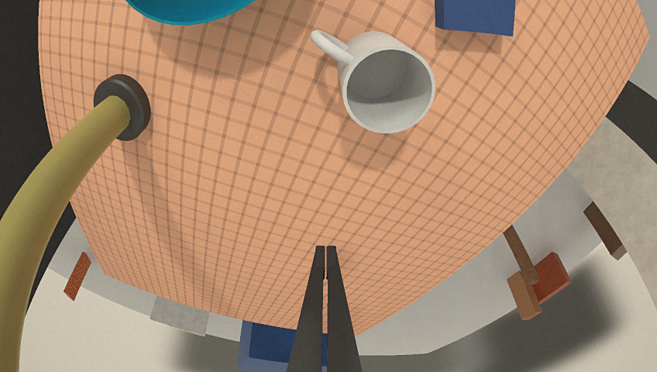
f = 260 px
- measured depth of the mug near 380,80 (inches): 10.2
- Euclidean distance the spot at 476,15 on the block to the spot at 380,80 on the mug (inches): 4.9
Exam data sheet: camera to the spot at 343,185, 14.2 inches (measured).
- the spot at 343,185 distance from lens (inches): 14.2
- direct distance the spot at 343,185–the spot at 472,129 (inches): 7.5
